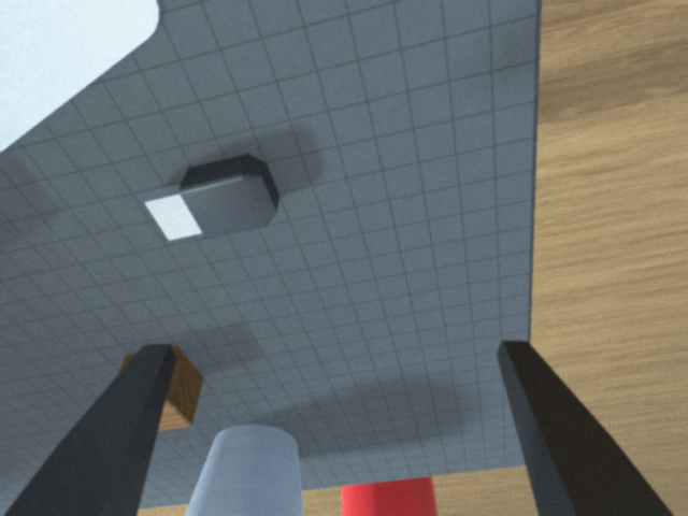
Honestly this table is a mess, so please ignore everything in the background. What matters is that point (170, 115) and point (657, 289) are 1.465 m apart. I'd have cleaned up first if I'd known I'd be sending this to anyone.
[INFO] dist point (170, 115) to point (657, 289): 1.465 m
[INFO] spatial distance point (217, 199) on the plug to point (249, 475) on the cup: 0.193 m
